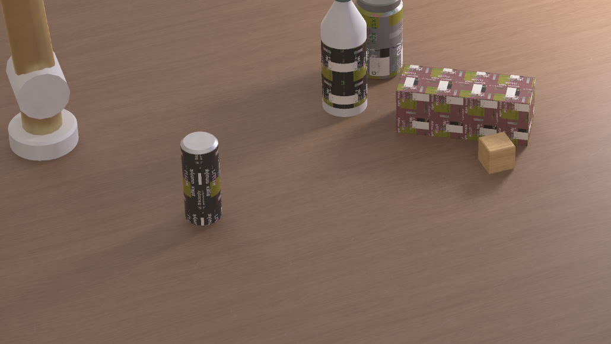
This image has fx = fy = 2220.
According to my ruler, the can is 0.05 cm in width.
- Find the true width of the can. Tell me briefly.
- That 0.05 cm doesn't fit this picture. I'd estimate 0.05 m.
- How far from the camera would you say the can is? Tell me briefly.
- I'd estimate 3.13 m.
